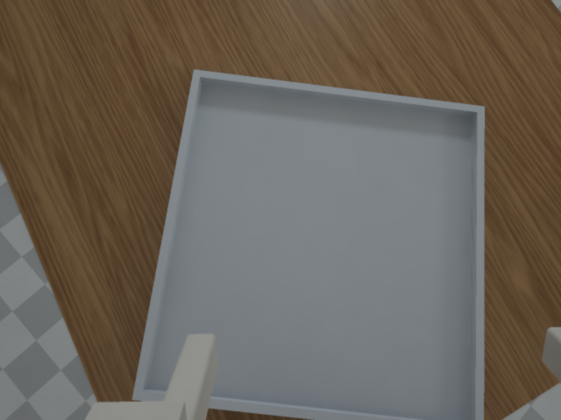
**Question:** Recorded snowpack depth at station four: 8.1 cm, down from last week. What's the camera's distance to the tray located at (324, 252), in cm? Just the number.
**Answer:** 23.1

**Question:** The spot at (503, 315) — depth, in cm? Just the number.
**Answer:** 22.8

